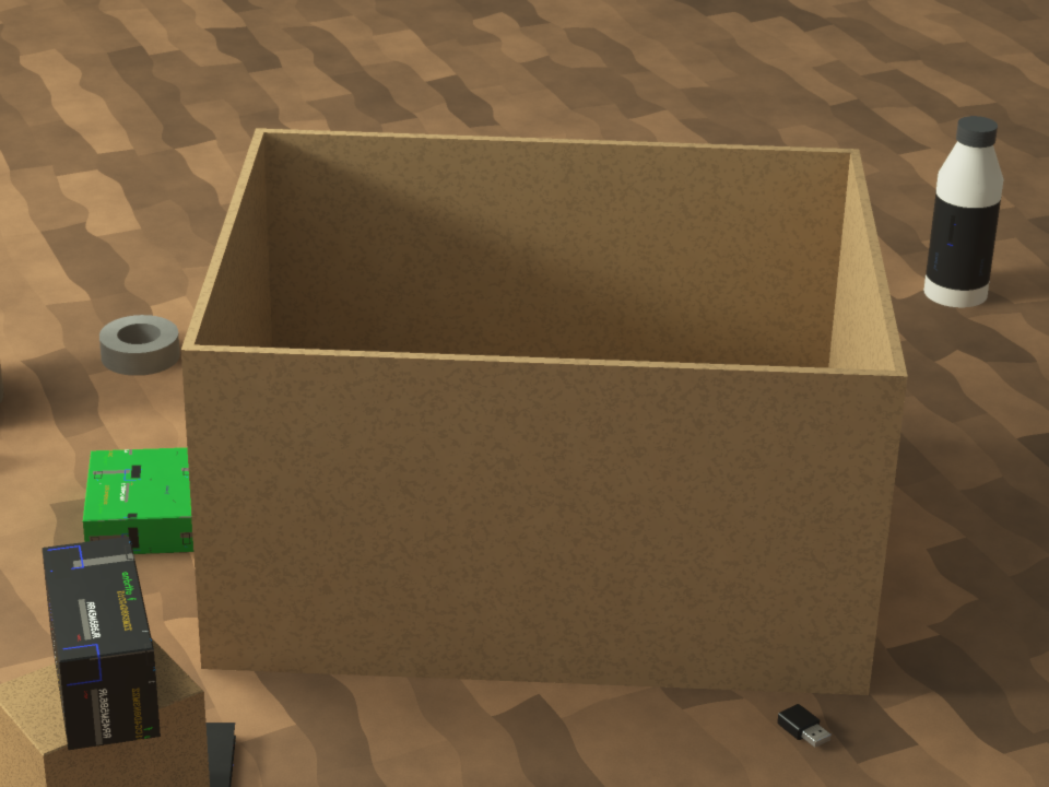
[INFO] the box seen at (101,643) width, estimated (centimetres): 4.7
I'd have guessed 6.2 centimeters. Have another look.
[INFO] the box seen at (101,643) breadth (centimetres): 4.7
